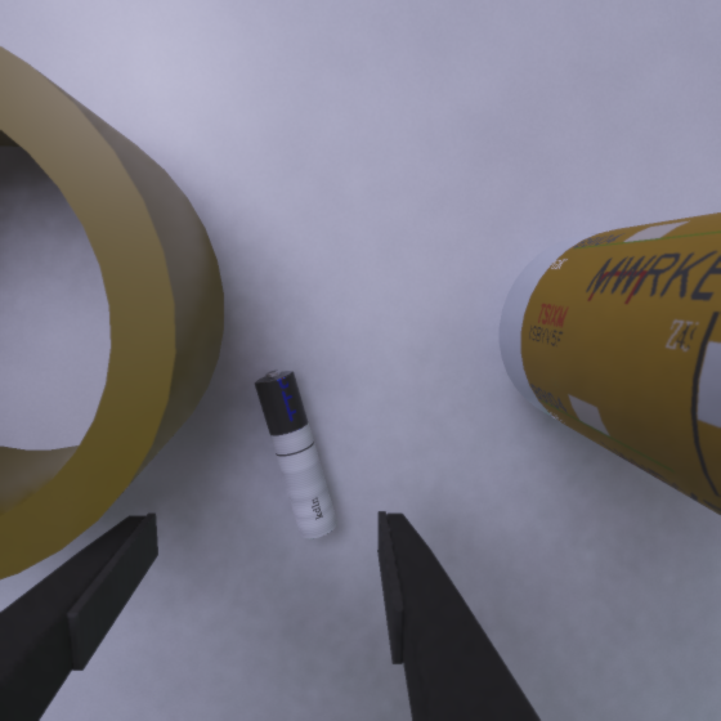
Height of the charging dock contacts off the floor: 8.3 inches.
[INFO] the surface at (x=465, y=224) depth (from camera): 5.3 inches
